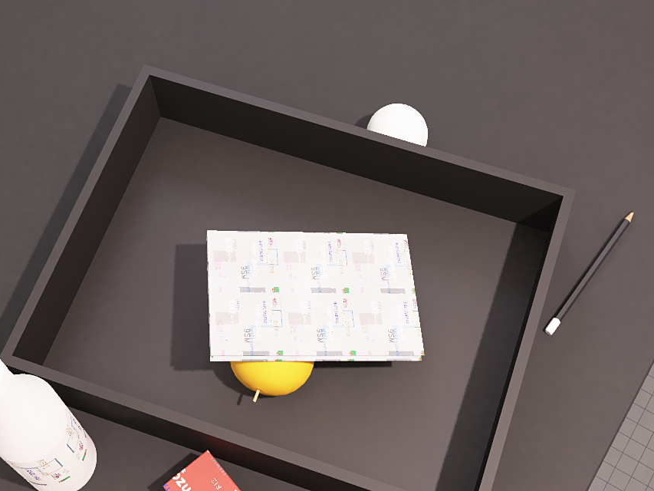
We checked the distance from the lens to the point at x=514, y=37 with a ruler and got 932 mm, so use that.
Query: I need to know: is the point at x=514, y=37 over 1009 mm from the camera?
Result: No.
